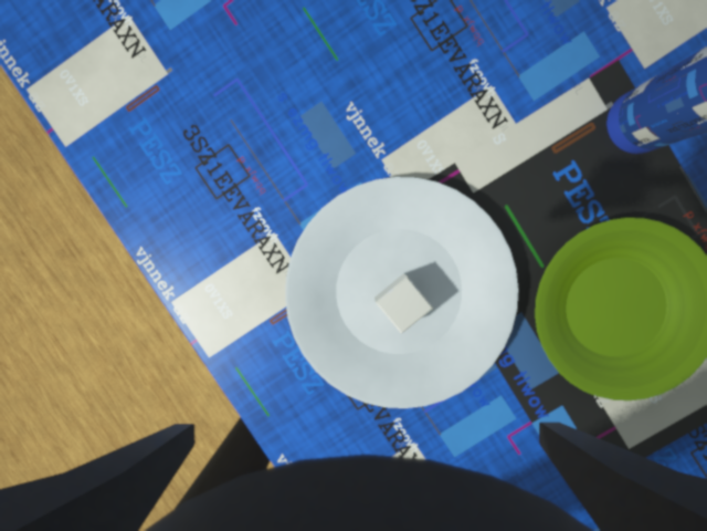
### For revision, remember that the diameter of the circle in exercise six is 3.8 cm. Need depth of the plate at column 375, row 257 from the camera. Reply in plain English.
It's 33.8 cm away.

